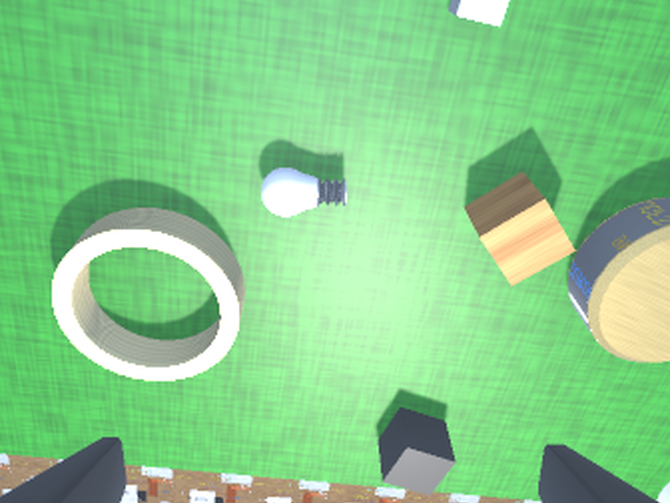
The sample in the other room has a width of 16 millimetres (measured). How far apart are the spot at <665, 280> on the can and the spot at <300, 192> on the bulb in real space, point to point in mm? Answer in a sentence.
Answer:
The spot at <665, 280> on the can and the spot at <300, 192> on the bulb are 180 millimetres apart.
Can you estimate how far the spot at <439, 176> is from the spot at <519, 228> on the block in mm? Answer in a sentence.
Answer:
Between the spot at <519, 228> on the block and the spot at <439, 176>, the distance is 48 millimetres.
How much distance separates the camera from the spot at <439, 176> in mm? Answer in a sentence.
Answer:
The spot at <439, 176> sits 281 millimetres from the camera.
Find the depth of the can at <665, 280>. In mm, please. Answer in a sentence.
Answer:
The distance from the camera to the can at <665, 280> is 272 millimetres.
